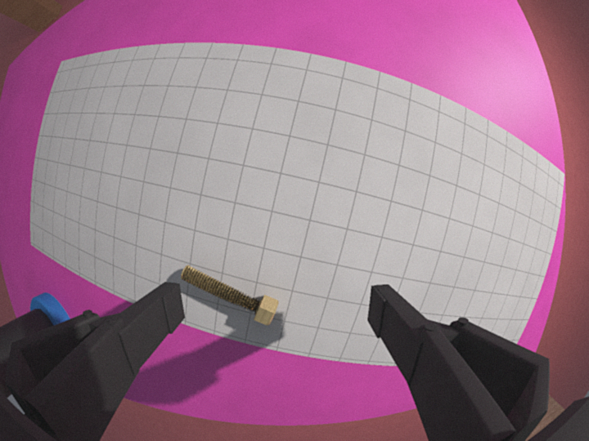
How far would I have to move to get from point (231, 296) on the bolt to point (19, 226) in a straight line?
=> 31.9 cm.
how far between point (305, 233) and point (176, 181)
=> 9.8 cm.
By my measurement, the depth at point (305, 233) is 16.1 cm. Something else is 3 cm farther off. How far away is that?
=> 19.1 cm.
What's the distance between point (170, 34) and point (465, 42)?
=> 25.7 cm.
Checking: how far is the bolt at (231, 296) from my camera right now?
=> 15.4 cm.
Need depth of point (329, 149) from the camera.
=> 15.4 cm.
